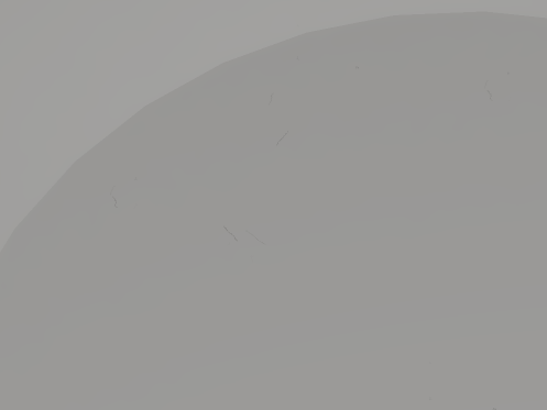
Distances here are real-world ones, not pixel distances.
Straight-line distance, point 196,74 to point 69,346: 4.2 cm.
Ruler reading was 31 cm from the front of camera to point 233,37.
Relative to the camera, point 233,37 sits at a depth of 31 cm.
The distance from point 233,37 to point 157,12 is 1.1 cm.
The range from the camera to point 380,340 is 29.1 cm.
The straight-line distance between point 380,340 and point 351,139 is 2.9 cm.
